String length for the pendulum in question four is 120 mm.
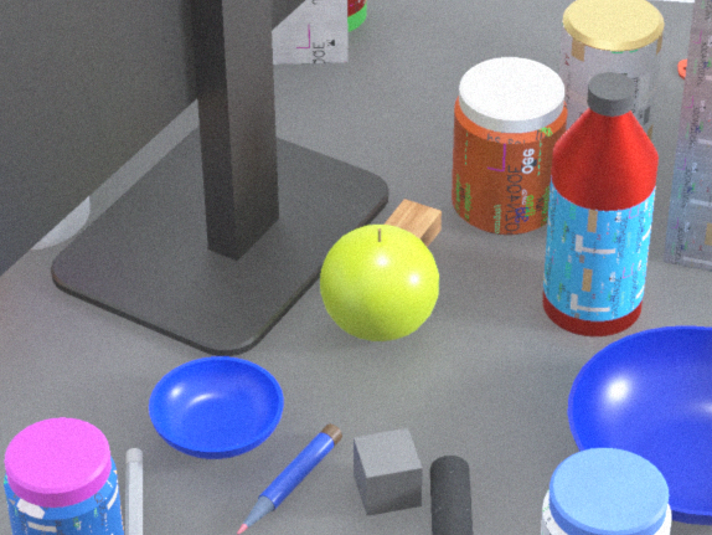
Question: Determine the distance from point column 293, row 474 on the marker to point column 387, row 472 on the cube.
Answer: The direct distance between point column 293, row 474 on the marker and point column 387, row 472 on the cube works out to 66 mm.

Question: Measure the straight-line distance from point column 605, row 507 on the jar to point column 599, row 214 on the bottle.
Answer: The vector from point column 605, row 507 on the jar to point column 599, row 214 on the bottle has a length of 260 mm.

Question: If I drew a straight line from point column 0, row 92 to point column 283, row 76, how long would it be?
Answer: The 3D distance between point column 0, row 92 and point column 283, row 76 comes to 485 mm.

